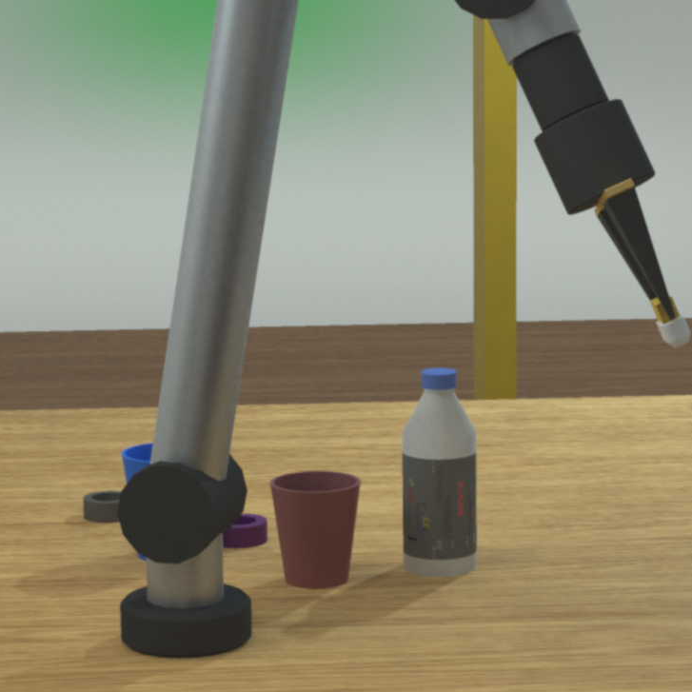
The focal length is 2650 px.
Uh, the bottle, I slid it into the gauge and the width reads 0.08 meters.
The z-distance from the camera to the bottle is 2.88 meters.
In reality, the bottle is 0.08 meters wide.
